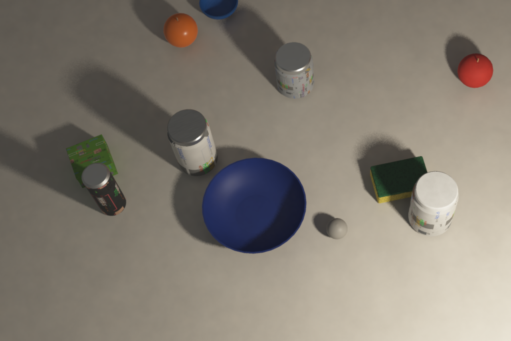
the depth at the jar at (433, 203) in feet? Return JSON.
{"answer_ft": 4.6}
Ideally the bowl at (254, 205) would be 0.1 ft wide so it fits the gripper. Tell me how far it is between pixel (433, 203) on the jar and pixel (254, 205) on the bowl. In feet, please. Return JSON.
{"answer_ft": 1.2}
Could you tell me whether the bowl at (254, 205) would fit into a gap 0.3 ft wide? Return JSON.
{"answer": false}
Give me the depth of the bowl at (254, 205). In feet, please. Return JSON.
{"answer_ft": 5.1}
